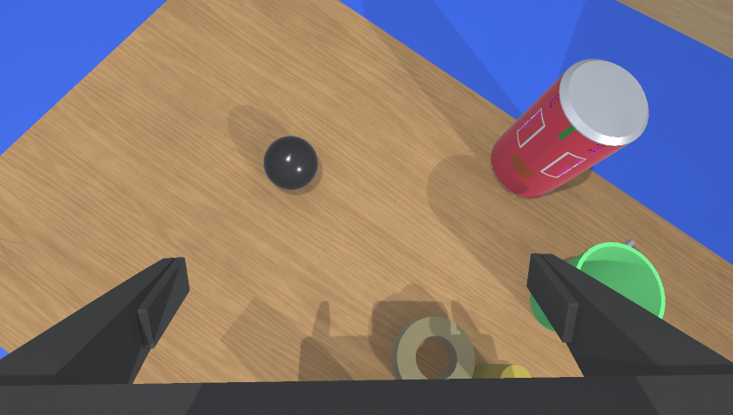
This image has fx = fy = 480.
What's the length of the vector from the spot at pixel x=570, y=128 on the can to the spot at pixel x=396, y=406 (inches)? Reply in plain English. It comes to 12.2 inches.
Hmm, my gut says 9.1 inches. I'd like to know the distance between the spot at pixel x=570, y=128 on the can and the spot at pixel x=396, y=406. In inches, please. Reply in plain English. Close to 12.2 inches.
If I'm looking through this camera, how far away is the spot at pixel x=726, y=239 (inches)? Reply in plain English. 17.8 inches, roughly.
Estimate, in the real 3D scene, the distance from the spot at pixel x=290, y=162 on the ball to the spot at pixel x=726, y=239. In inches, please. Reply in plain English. About 16.2 inches, straight-line.
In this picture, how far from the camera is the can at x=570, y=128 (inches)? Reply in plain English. 12.7 inches, roughly.
